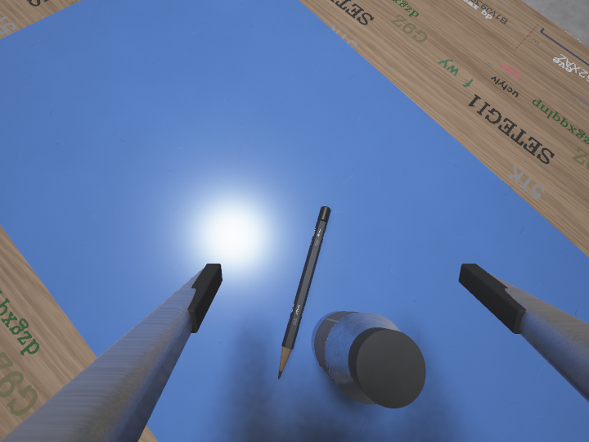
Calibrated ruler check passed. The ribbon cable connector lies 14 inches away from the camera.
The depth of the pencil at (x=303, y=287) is 8 inches.
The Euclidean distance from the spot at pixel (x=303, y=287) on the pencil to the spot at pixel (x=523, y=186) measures 9 inches.
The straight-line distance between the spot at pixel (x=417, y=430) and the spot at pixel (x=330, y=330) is 4 inches.
